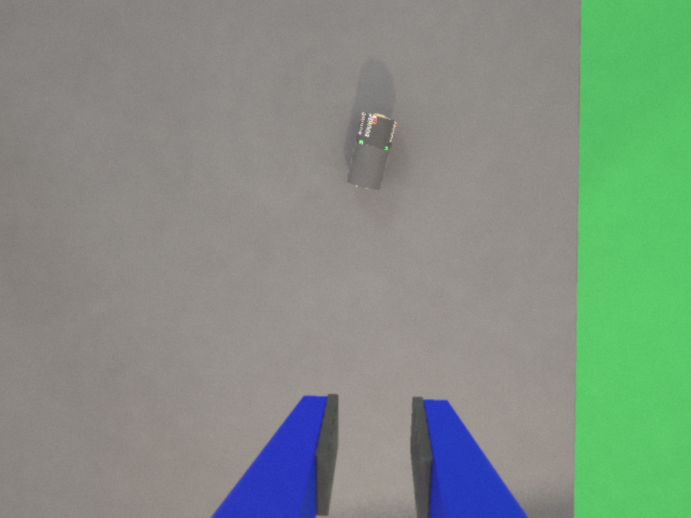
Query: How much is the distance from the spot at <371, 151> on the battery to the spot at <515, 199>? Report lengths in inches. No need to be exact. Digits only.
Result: 5
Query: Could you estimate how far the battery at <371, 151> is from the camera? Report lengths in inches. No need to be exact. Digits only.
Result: 12
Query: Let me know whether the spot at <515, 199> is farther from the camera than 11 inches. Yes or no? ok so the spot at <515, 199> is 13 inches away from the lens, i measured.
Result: Yes.
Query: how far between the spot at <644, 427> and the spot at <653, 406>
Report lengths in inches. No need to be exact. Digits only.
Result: 3
